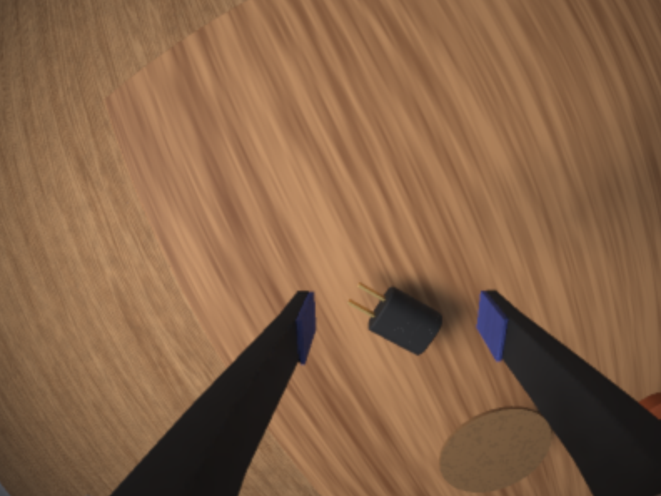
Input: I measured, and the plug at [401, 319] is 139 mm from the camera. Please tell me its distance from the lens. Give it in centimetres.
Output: 13.9 centimeters.
